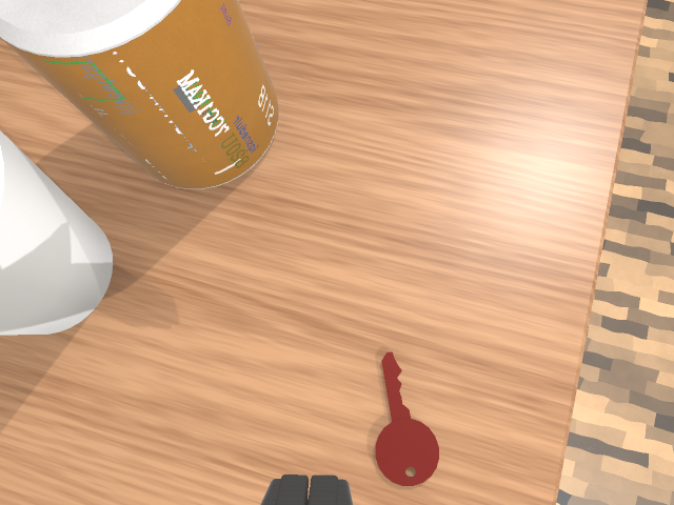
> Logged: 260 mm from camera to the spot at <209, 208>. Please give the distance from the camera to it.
260 mm
